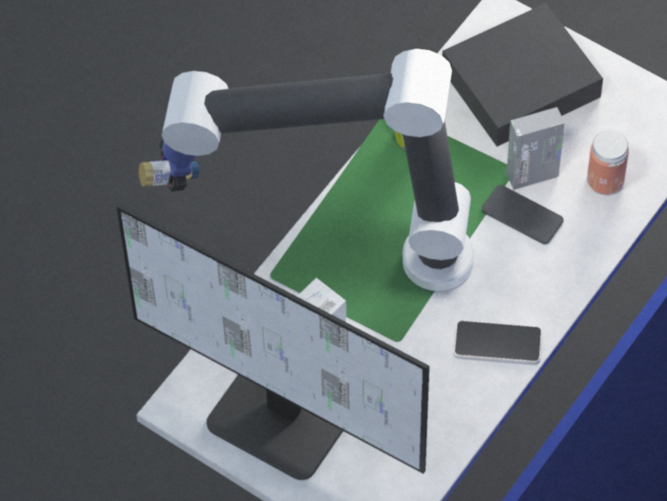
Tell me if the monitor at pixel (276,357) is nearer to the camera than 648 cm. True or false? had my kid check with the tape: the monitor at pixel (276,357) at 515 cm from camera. True.
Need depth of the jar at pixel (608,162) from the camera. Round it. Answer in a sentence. The depth of the jar at pixel (608,162) is 558 cm.
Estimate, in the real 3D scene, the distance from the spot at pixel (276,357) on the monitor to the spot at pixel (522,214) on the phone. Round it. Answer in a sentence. Taking depth into account, the spot at pixel (276,357) on the monitor and the spot at pixel (522,214) on the phone are 79 cm apart.
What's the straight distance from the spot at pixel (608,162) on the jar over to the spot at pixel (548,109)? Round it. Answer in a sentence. From the spot at pixel (608,162) on the jar to the spot at pixel (548,109) it is 24 cm.
